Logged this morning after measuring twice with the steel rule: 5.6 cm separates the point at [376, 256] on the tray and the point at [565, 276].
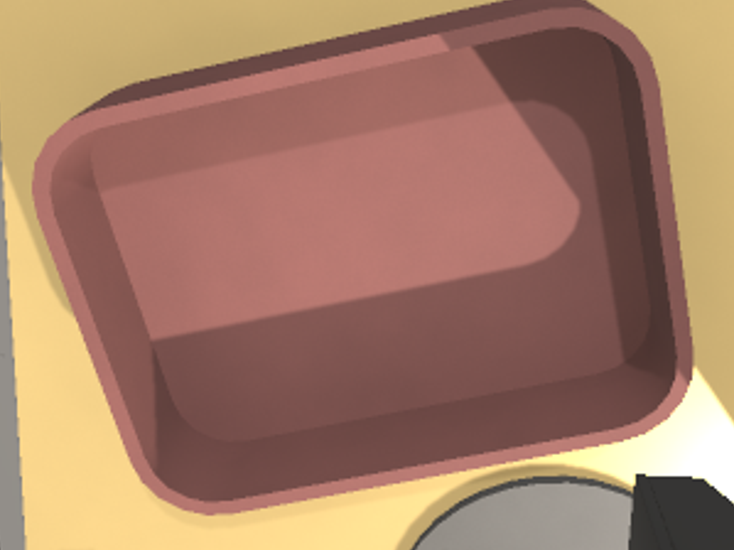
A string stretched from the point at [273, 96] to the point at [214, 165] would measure 2.6 cm.
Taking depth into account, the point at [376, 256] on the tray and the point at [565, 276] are 5.6 cm apart.
